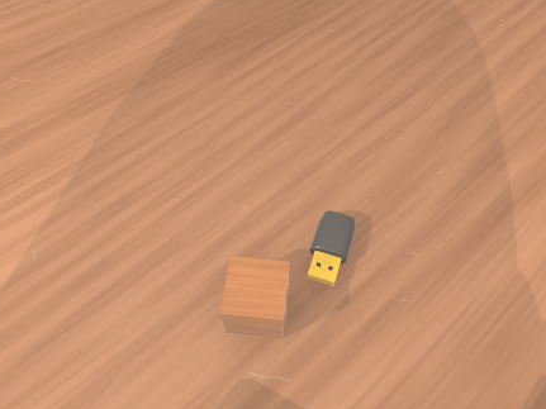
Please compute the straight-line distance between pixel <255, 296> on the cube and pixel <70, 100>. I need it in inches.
6.7
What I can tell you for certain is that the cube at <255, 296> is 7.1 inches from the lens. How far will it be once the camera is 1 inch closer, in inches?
6.1
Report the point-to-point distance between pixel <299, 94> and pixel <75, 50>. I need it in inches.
6.3
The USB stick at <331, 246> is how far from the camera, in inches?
8.2
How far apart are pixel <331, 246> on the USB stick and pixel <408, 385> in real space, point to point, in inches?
2.6
